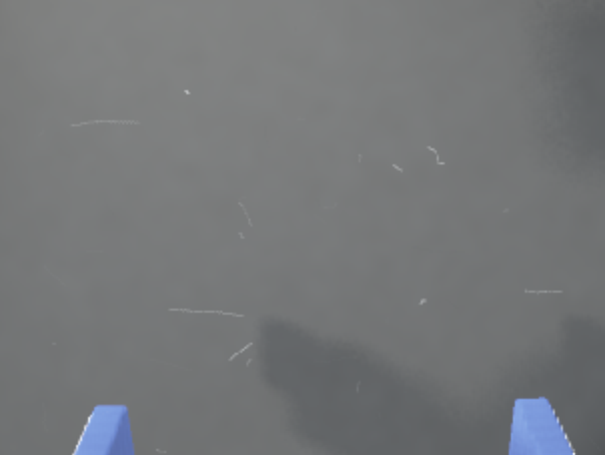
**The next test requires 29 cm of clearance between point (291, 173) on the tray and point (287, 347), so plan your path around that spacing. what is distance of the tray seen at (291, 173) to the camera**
approximately 17 cm

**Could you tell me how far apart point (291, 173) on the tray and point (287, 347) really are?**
approximately 6 cm

